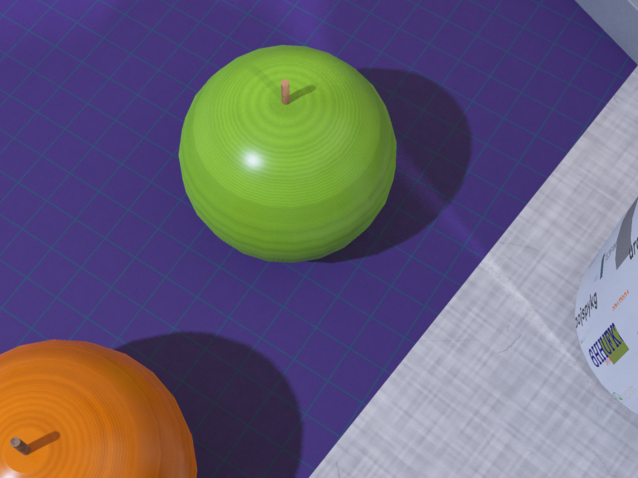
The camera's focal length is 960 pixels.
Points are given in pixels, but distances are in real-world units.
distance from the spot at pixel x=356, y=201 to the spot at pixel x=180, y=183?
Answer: Roughly 3.3 in in a straight line.
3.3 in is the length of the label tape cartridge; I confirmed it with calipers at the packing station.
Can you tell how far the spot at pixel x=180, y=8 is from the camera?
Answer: It's 15.2 in away.
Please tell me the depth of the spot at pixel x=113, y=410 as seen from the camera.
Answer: It's 9.9 in away.
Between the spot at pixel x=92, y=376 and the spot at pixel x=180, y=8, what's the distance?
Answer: Close to 7.2 in.
